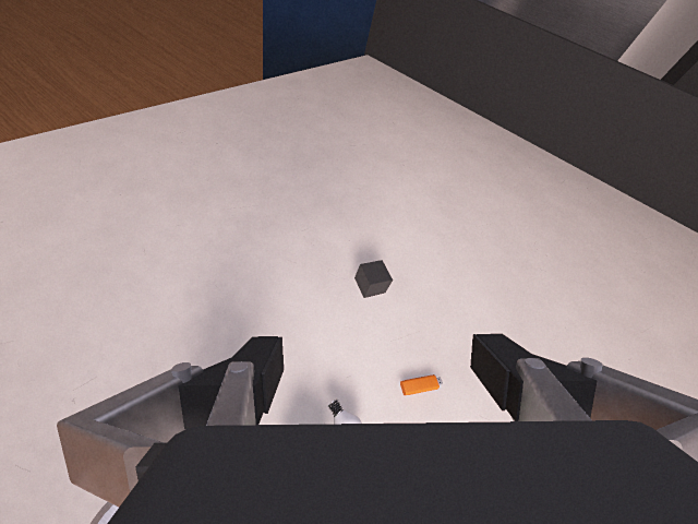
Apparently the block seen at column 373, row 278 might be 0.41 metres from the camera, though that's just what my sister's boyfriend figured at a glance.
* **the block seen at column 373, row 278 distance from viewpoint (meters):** 0.363
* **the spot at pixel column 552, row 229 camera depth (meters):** 0.567
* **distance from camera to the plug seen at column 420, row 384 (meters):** 0.321
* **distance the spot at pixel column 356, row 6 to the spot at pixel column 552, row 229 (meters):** 0.966
